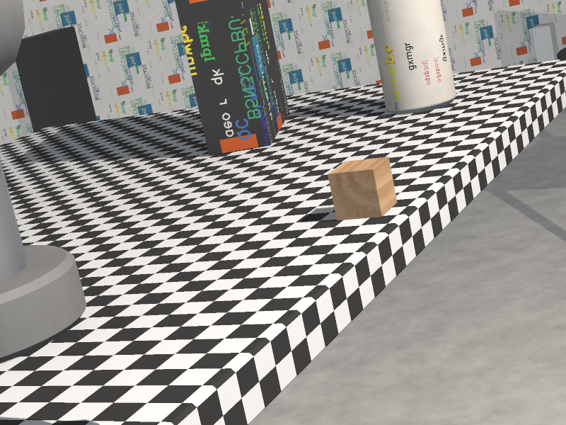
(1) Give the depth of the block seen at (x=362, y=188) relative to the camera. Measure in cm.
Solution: 74.2 centimeters.
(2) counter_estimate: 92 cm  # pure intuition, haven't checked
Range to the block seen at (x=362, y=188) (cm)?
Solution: 74.2 centimeters.
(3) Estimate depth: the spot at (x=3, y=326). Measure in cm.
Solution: 60.6 centimeters.
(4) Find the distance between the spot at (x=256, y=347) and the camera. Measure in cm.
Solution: 55.7 centimeters.
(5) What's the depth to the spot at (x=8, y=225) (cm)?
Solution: 64.1 centimeters.
